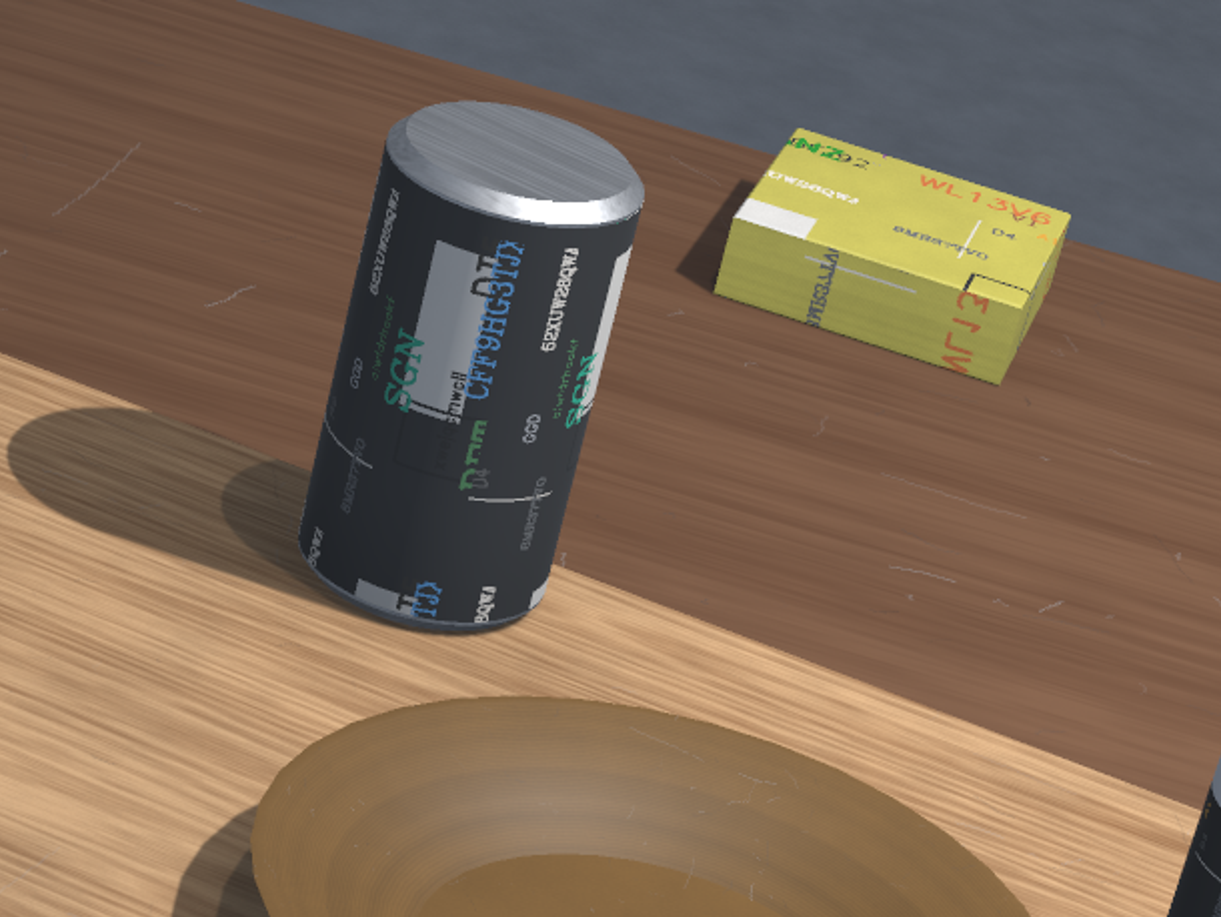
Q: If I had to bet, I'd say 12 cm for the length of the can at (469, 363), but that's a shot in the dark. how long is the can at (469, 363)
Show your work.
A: Depth ≈ 124.5 cm
Opposite edges: (401, 621), (529, 110)
Size in the image = sqrt((529 - 401)^2 + (621 - 110)^2) = 527 px
Focal length ≈ 4900 px
Physical size = depth * size in the image / focal length = 124.5 * 527 / 4900 = 13.4 cm
